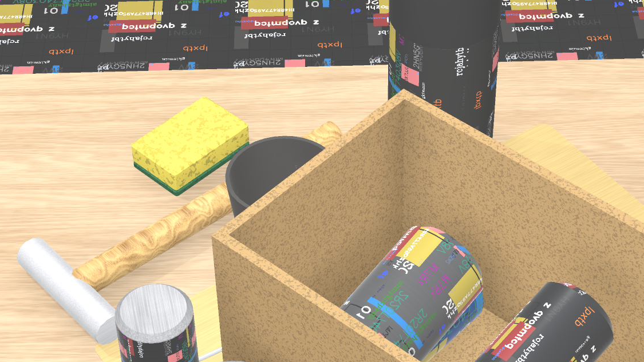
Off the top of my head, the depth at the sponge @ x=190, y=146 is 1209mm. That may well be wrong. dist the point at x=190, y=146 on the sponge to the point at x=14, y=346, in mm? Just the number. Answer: 233
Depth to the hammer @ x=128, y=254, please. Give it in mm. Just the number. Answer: 1329
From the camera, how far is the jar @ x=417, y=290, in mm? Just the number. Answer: 1143
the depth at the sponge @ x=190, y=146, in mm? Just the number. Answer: 1414
